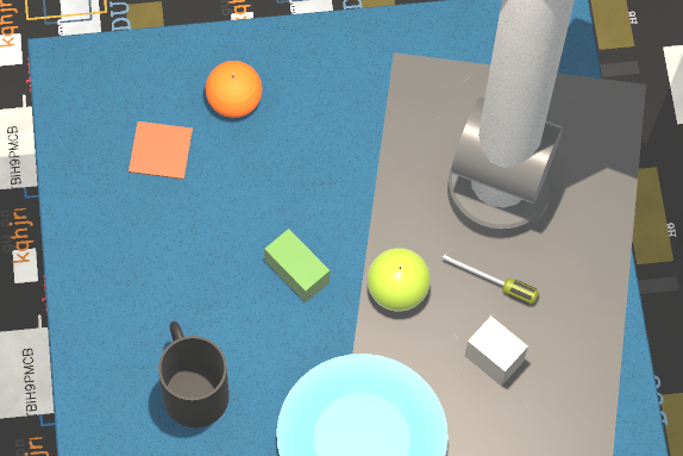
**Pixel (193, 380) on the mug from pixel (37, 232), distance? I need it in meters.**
1.1

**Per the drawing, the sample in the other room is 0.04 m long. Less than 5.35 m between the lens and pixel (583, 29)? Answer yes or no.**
yes

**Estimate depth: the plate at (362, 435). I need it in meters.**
2.65

